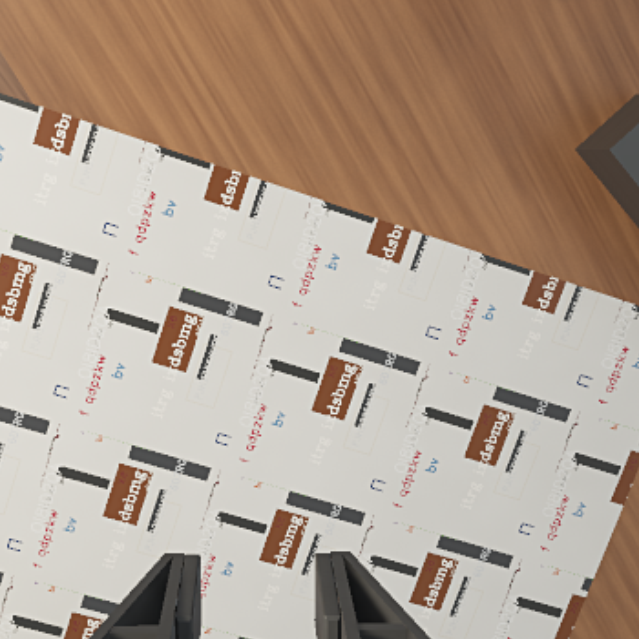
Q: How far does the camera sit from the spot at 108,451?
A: It's about 36 centimeters away.
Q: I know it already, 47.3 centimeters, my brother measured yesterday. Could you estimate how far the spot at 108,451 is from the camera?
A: 47.3 centimeters, going by the figure you gave.
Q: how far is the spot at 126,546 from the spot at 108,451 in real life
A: Straight line: 5 centimeters.
